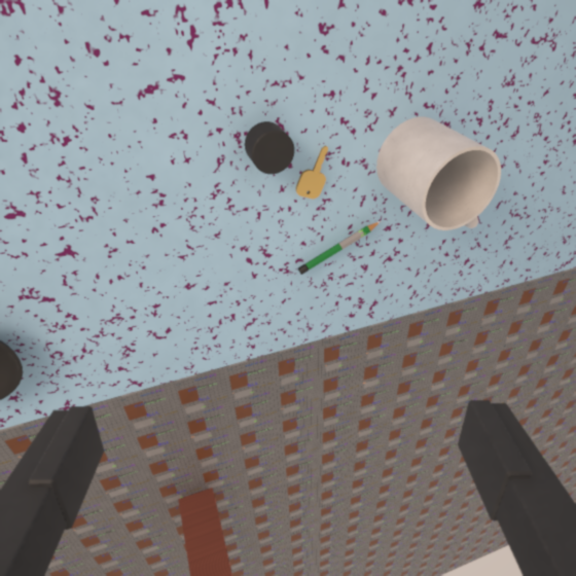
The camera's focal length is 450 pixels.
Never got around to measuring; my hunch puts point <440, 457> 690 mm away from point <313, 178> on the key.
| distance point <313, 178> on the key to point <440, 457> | 2566 mm |
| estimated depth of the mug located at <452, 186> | 438 mm |
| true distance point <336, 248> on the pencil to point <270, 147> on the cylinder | 147 mm |
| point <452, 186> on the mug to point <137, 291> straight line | 322 mm |
